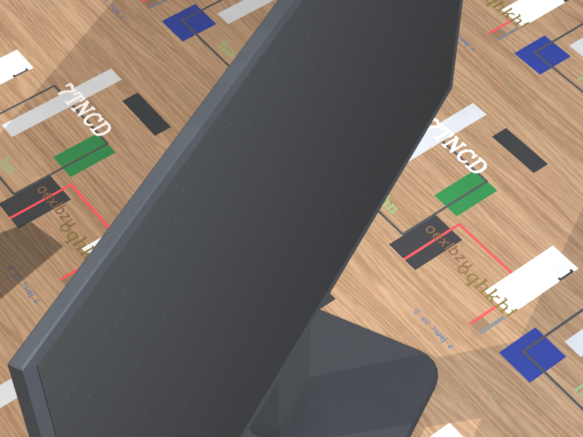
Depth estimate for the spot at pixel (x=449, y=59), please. 115.4 centimetres.
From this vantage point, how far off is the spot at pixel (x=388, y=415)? 115.8 centimetres.
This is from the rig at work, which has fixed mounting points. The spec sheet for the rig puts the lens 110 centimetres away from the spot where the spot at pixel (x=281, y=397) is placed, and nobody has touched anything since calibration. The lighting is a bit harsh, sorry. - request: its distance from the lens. 110 centimetres.
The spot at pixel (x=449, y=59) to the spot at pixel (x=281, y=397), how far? 31.4 centimetres.
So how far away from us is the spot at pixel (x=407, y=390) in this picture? 118.4 centimetres.
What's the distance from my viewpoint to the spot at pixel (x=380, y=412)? 117.1 centimetres.
